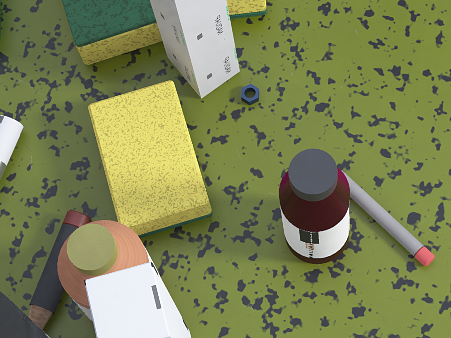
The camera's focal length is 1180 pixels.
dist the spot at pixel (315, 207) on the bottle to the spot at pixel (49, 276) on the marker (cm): 20.8
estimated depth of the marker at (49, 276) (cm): 83
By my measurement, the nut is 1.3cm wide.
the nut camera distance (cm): 89
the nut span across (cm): 1.3
